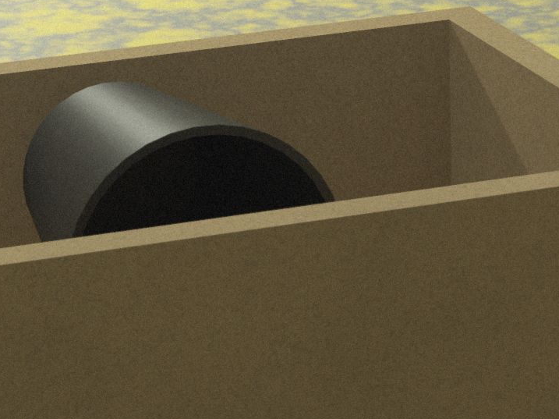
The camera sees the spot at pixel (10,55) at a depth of 132.2 centimetres.
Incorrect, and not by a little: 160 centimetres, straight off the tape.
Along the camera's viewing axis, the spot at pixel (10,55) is 160 centimetres out.
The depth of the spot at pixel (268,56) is 126.7 centimetres.
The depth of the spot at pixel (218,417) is 105.4 centimetres.
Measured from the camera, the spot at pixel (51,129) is 118.2 centimetres away.
